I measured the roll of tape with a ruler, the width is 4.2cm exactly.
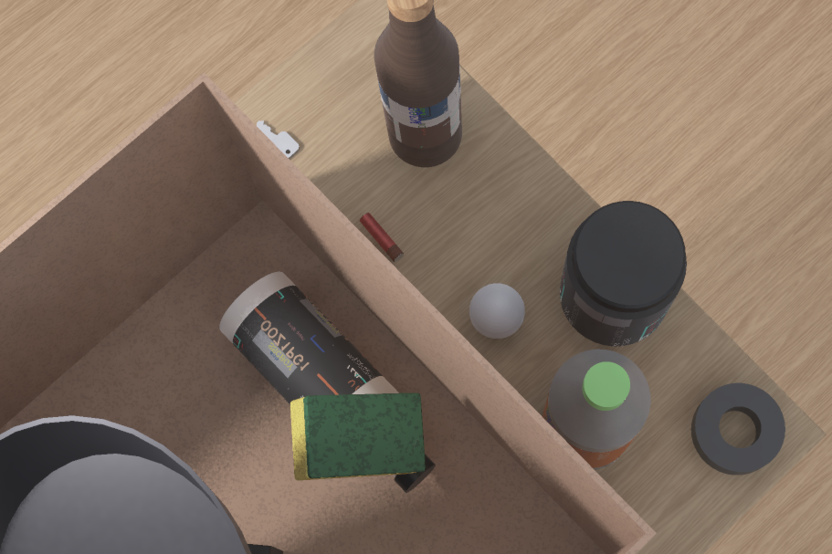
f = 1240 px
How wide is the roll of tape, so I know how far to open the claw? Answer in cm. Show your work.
True span ≈ 4.2 cm (your figure)
There's nothing to calculate: the width is 4.2 cm.
